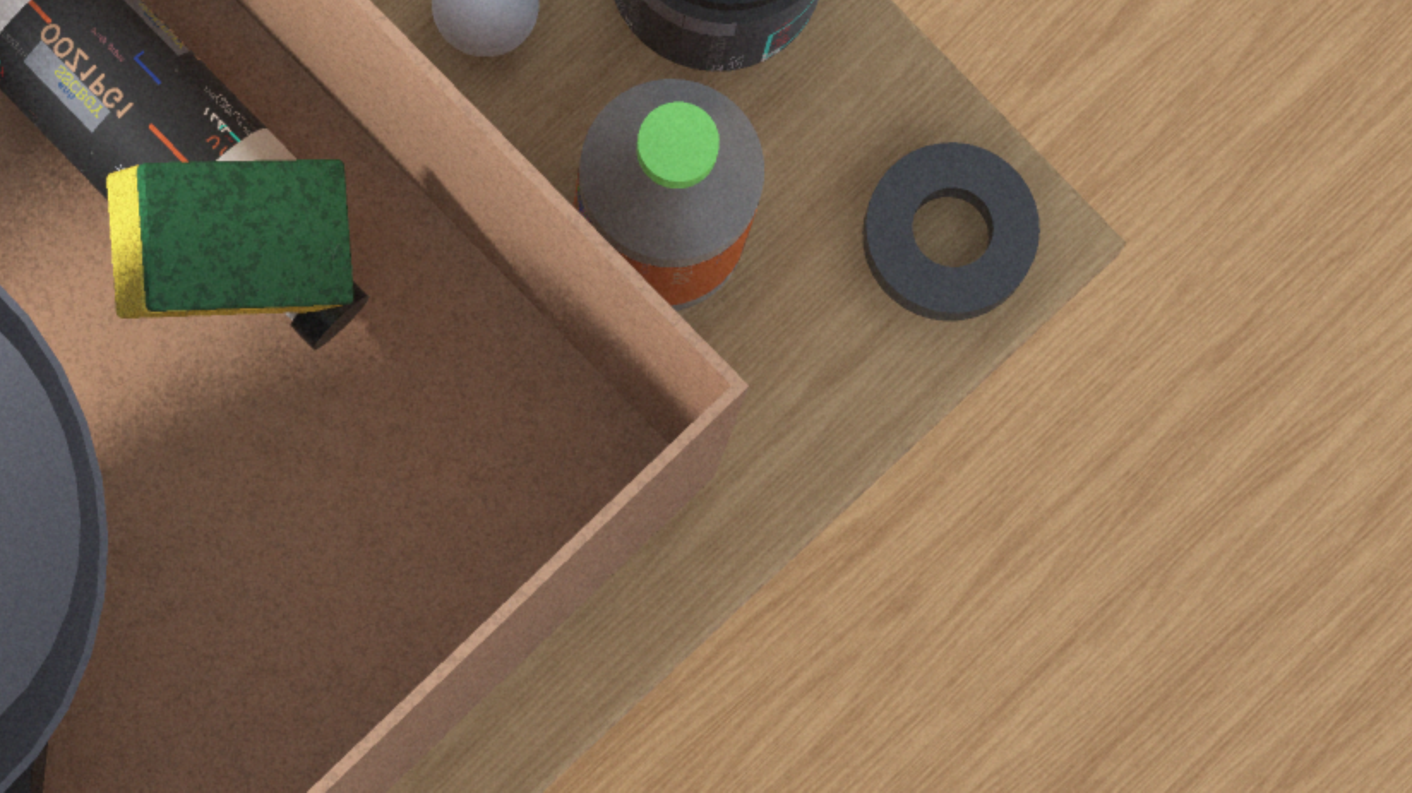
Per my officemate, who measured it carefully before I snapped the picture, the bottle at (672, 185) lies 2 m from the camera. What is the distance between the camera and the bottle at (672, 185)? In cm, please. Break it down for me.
Distance from the camera = 200.0 cm, as given
Answer: 200.0 cm
